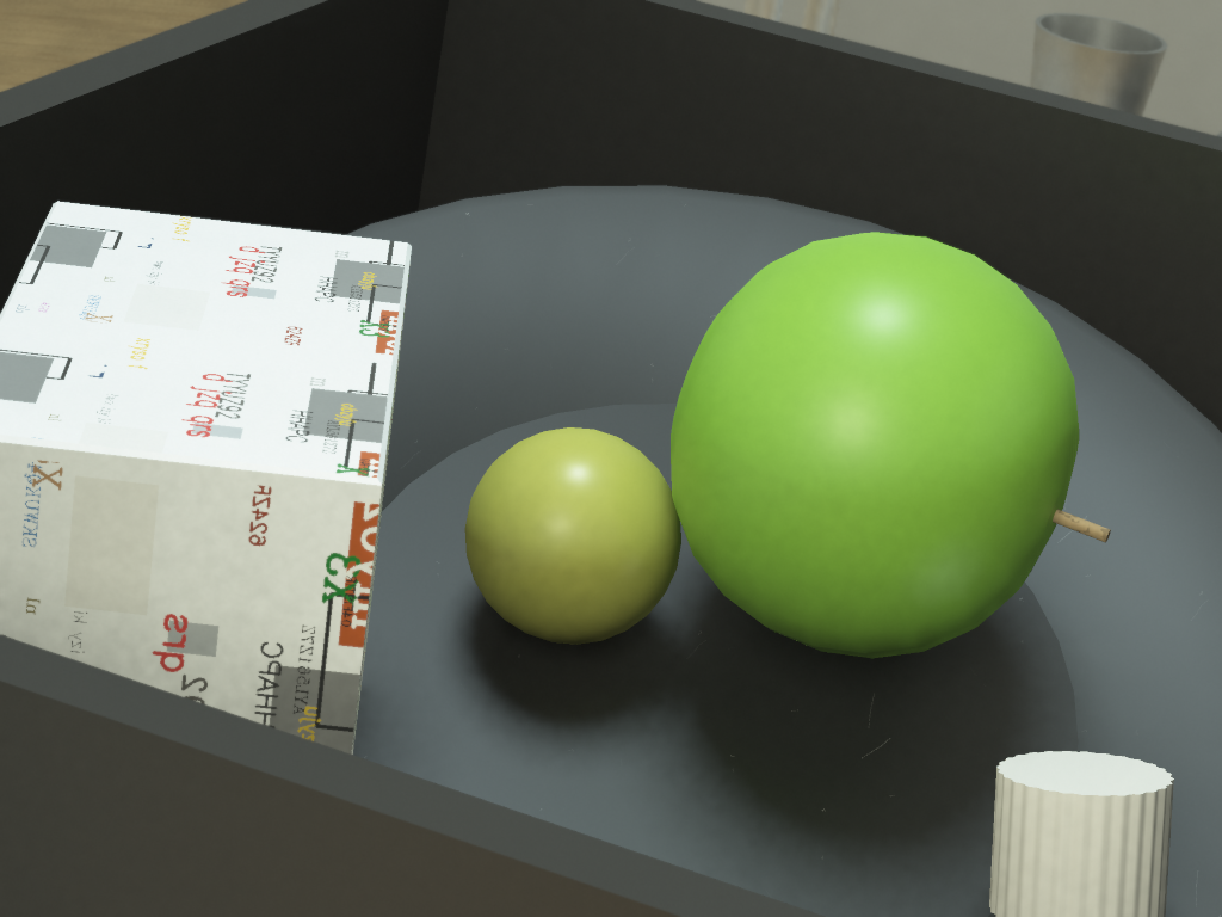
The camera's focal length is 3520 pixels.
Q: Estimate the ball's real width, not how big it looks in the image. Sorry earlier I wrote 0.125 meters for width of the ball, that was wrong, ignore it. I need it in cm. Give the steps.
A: Depth ≈ 64.1 cm
Edge pixels: (496, 459), (649, 612)
Span in pixels = √((649 - 496)² + (612 - 459)²) = 216 px
Physical span = depth × span in pixels / focal length = 64.1 × 216 / 3520 = 3.9 cm
